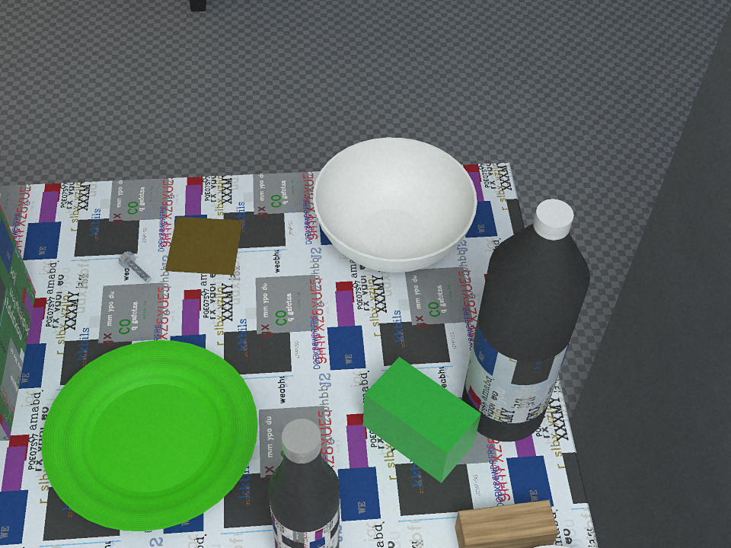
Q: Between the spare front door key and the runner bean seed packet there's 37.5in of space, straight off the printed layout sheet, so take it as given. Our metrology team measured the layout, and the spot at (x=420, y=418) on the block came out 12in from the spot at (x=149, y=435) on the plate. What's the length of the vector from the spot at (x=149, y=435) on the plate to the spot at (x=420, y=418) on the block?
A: 12in.
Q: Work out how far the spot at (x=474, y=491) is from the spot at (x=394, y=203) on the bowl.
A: Approximately 16.2in.
